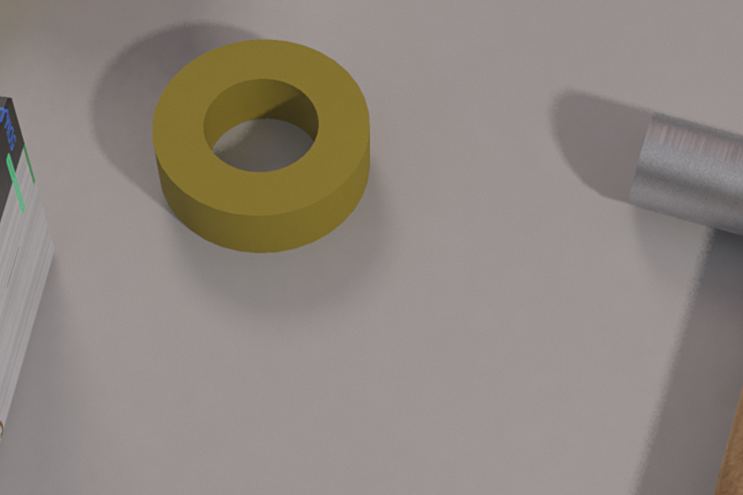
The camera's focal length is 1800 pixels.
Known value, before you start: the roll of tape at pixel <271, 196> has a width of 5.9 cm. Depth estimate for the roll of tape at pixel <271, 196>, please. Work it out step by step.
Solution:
Physical span = 5.9 cm (given)
Endpoints: (154, 146), (369, 146)
Span in pixels = 369 − 154 = 215 px
Depth = focal length × physical span / span in pixels = 1800 × 5.9 / 215 = 49.4 cm
